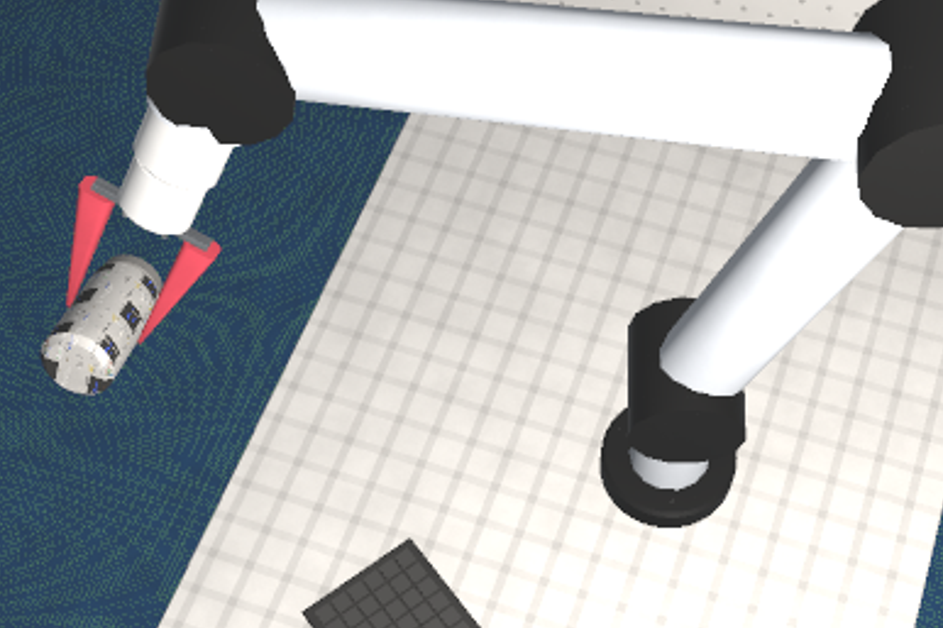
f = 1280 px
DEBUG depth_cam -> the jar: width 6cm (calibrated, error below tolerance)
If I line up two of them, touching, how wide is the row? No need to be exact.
That would be 12cm.

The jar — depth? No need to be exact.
The range from the camera to the jar is 110cm.

